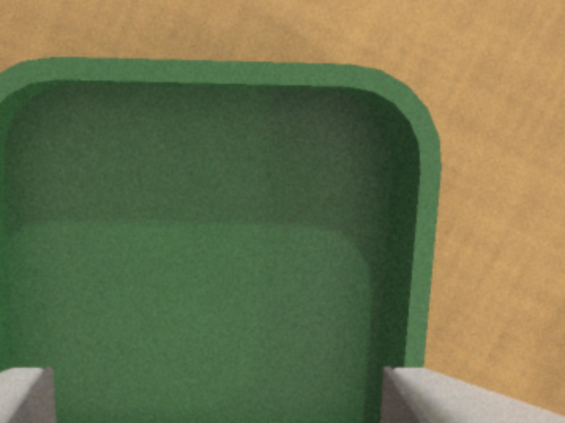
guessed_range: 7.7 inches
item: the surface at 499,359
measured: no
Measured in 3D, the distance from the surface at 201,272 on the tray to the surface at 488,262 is 4.7 inches.
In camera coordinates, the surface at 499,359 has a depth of 10.5 inches.
